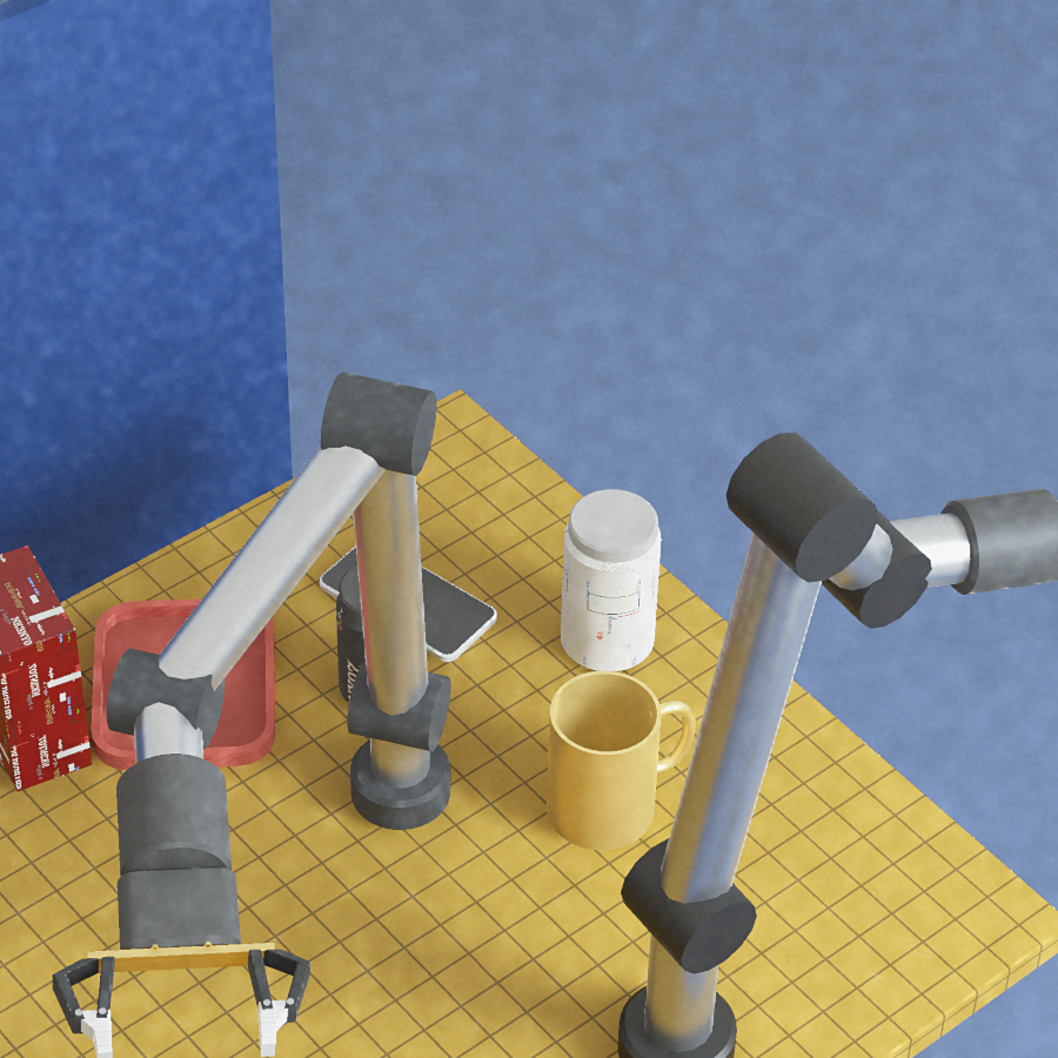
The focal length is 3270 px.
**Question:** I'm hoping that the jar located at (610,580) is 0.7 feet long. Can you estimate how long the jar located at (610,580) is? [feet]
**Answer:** Approx. 0.5 feet

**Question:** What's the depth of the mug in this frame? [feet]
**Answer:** Approx. 8.1 feet

